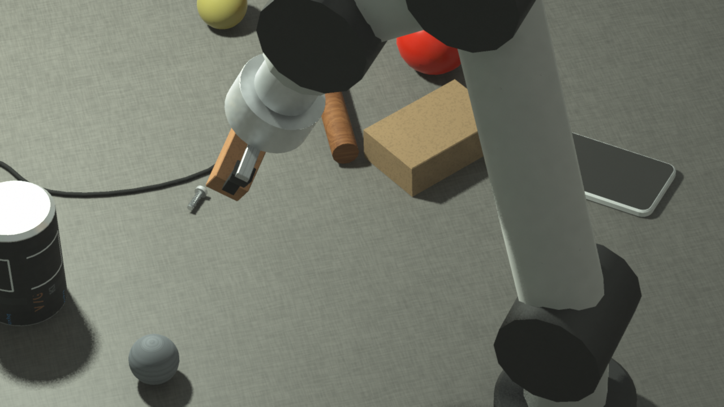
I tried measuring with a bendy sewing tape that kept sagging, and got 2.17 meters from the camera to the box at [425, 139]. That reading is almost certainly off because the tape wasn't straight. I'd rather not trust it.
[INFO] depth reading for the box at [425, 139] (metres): 2.46
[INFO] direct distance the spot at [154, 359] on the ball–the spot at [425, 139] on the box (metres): 0.35
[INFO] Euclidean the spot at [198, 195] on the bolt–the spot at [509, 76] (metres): 0.54
